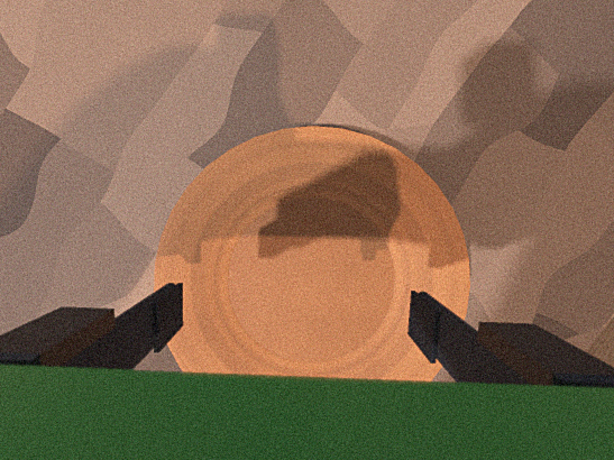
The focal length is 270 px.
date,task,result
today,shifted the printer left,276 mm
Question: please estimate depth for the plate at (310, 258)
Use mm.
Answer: 187

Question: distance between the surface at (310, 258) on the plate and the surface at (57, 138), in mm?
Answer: 187

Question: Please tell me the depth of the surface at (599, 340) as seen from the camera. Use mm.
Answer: 1170

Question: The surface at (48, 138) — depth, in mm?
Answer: 171

